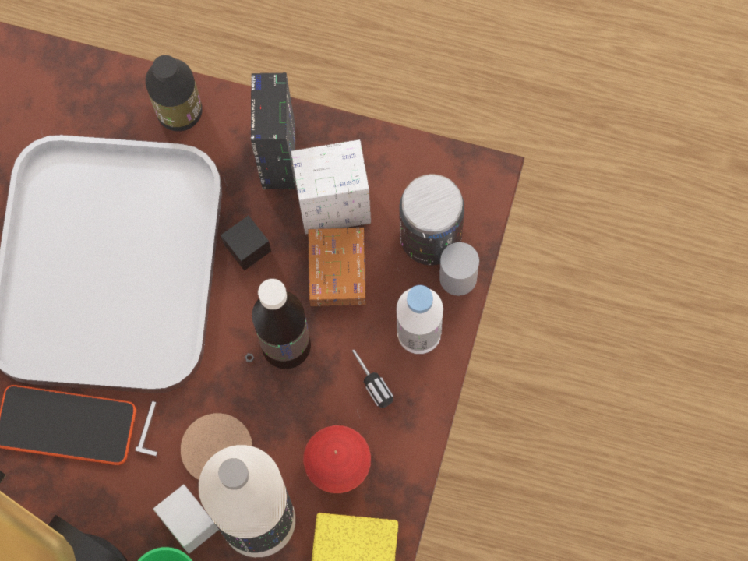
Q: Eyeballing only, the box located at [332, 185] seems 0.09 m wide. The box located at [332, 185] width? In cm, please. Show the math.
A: Distance ≈ 206.0 cm
Edge pixels: (297, 192), (366, 181)
Span in pixels = √((366 - 297)² + (192 - 181)²) = 70 px
Focal length ≈ 1750 px
True span = distance · span in pixels / focal length = 206.0 · 70 / 1750 = 8.2 cm
